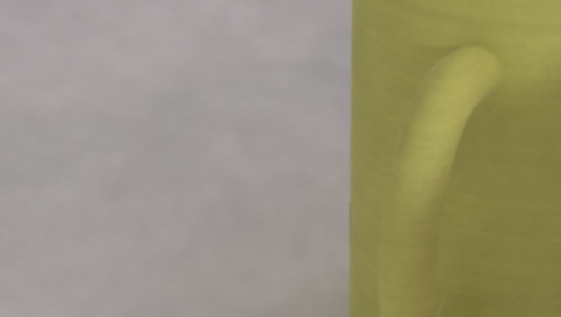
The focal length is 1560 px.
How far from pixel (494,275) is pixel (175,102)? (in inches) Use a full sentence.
The Euclidean distance from pixel (175,102) to pixel (494,275) measures 6.9 inches.
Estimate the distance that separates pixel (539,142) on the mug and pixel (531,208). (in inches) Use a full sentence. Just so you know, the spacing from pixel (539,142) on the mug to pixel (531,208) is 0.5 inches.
A straight line from pixel (539,142) on the mug to pixel (531,208) would be 0.5 inches long.
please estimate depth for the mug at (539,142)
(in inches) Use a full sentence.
Along the camera's viewing axis, the mug at (539,142) is 10.4 inches out.
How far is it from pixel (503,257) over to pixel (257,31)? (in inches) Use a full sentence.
From pixel (503,257) to pixel (257,31) it is 8.2 inches.
